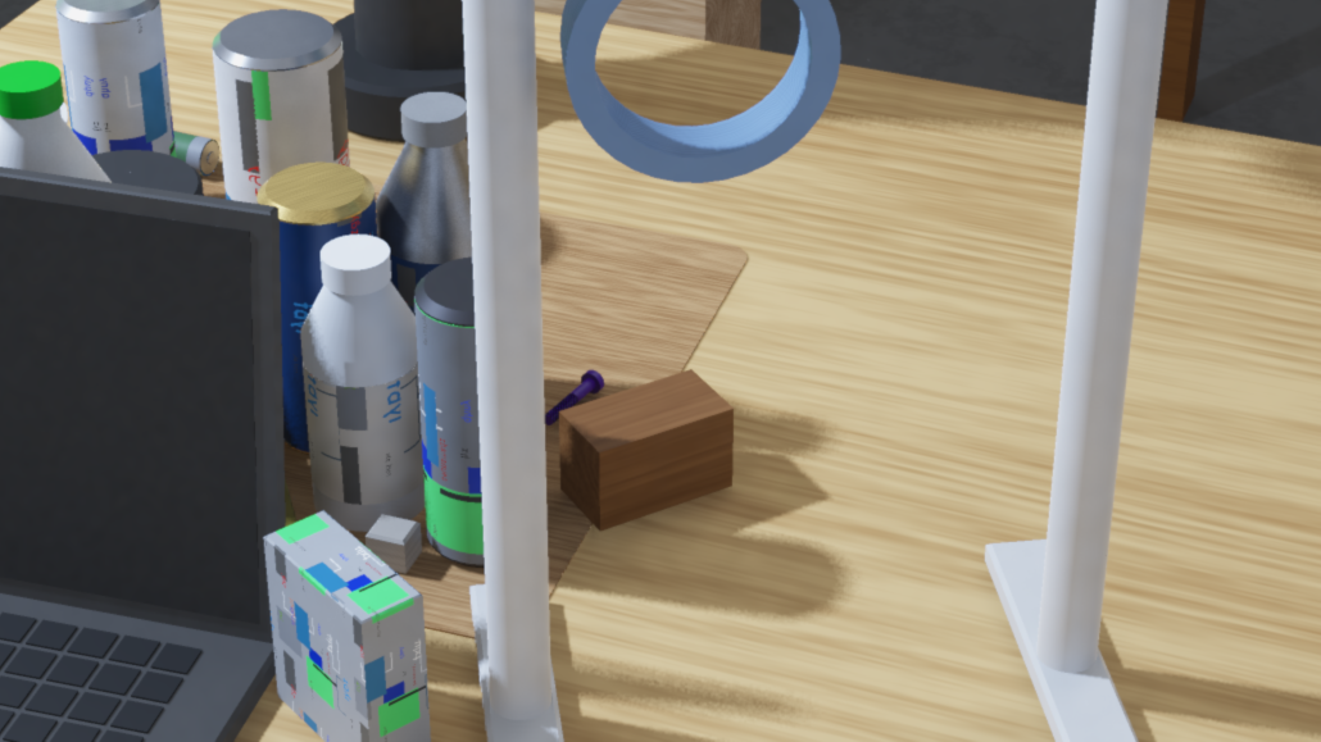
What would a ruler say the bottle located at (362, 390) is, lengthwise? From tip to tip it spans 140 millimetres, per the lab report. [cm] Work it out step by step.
Physical size: about 14.0 cm (your figure)
No estimate is needed, so the answer is 14.0 cm.
